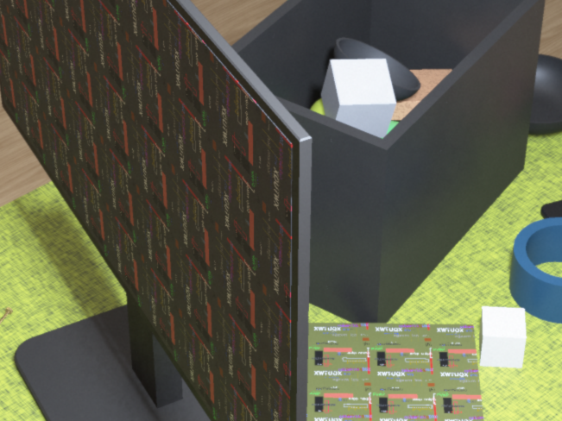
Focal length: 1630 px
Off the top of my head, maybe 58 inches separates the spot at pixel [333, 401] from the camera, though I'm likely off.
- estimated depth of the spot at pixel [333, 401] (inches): 57
